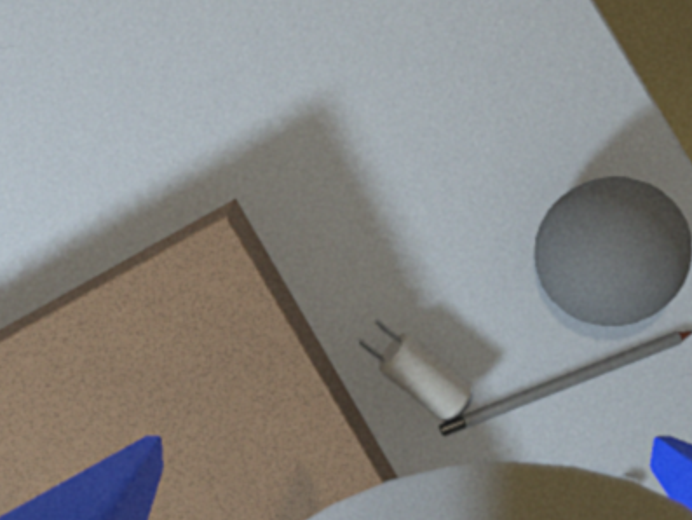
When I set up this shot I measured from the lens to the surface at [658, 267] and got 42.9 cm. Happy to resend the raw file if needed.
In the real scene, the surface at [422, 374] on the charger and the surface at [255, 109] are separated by 19.7 cm, point to point.
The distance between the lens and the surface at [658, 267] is 42.9 cm.
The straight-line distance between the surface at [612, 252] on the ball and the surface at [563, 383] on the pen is 13.3 cm.
